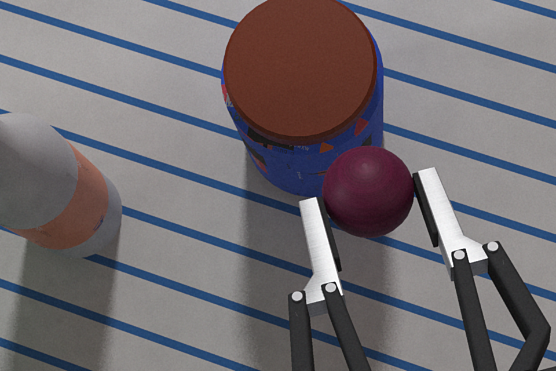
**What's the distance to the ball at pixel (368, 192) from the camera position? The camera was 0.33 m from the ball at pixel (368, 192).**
0.33 m

